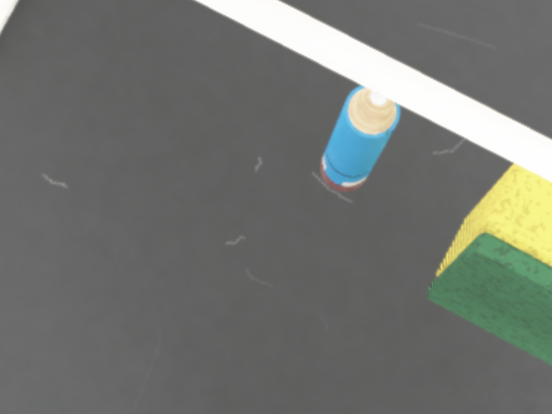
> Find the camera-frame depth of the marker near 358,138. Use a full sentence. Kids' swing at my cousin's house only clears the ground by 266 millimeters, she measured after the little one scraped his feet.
The marker near 358,138 sits 563 millimeters from the camera.
